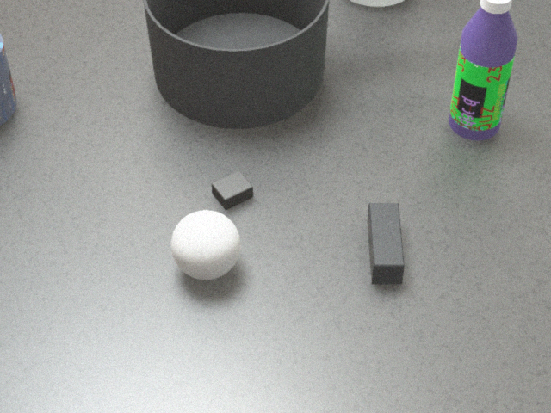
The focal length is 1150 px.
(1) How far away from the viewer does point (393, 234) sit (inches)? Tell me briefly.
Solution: Seen from the camera, point (393, 234) lies at a depth of 44.1 in.
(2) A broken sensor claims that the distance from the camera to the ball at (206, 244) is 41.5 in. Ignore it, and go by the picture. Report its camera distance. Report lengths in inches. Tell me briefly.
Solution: In camera coordinates, the ball at (206, 244) has a depth of 42.3 in.
